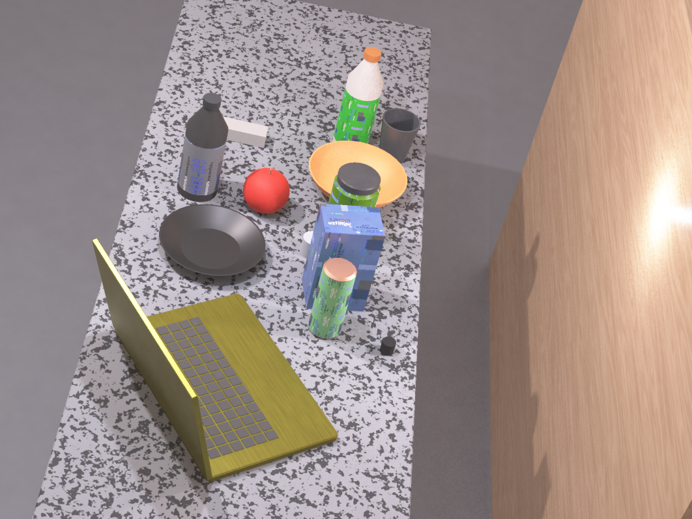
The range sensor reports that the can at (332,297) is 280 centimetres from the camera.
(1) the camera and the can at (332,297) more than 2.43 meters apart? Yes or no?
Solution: Yes.
